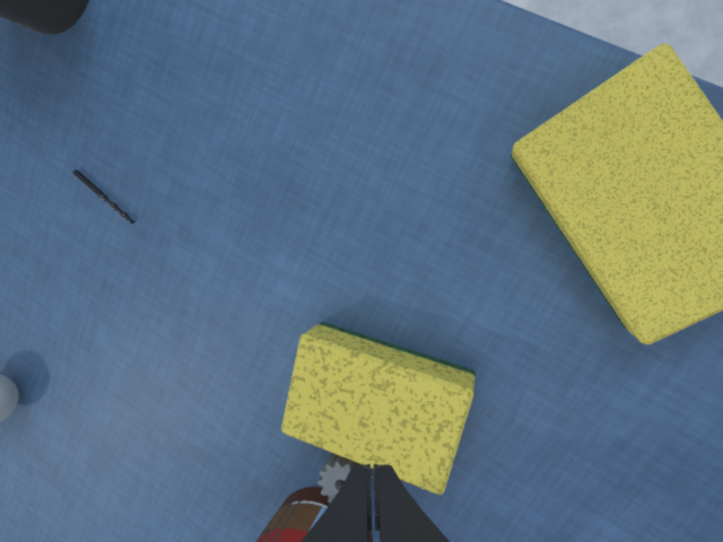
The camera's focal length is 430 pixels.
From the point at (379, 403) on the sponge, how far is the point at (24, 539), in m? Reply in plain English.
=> A straight line from the point at (379, 403) on the sponge to the point at (24, 539) would be 0.381 metres long.
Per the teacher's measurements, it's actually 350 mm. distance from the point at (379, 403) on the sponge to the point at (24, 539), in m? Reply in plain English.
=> Measured in 3D, the distance from the point at (379, 403) on the sponge to the point at (24, 539) is 0.35 metres.
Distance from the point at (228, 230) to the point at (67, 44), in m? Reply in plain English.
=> The vector from the point at (67, 44) to the point at (228, 230) has a length of 0.16 metres.
